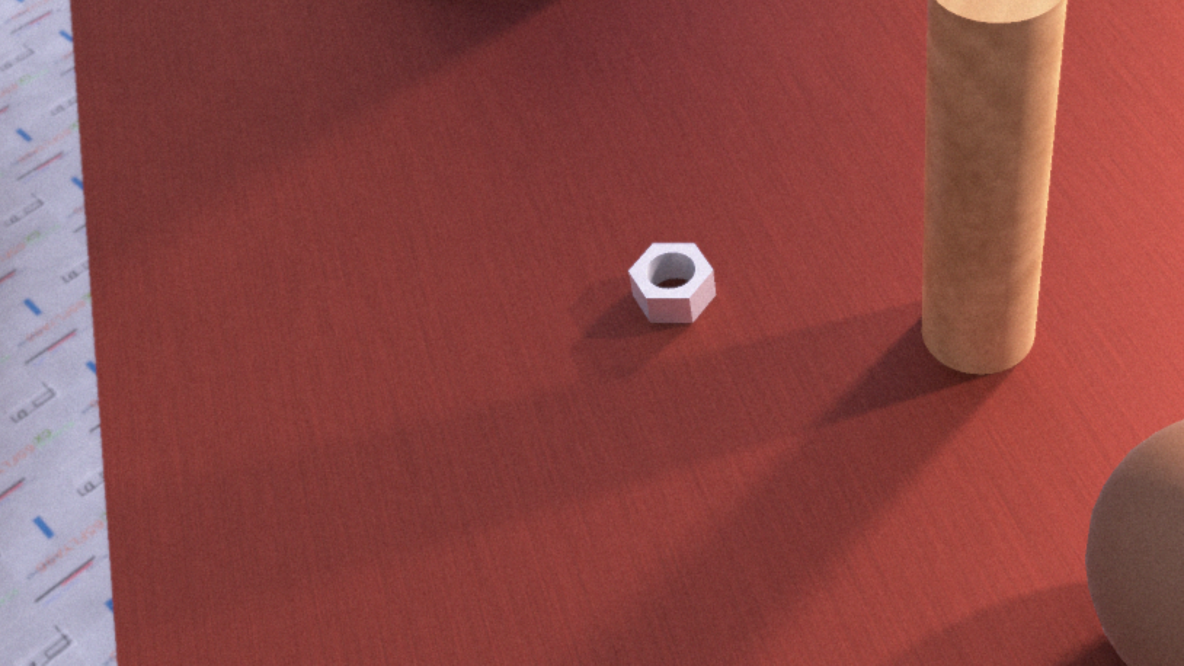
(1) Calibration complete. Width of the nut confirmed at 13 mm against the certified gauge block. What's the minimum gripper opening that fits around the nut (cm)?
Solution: 1.3 cm
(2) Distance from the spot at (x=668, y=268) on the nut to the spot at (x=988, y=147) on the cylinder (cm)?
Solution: 6.9 cm
